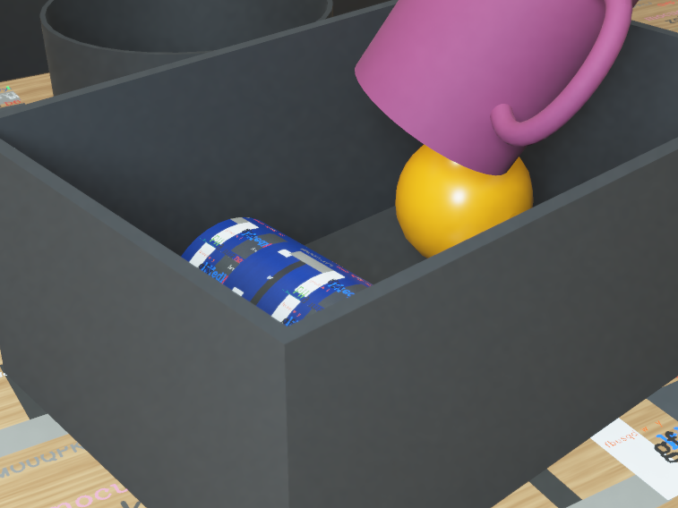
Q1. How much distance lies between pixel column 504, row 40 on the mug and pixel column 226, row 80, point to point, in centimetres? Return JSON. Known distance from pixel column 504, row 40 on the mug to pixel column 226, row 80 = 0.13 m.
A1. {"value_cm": 13}

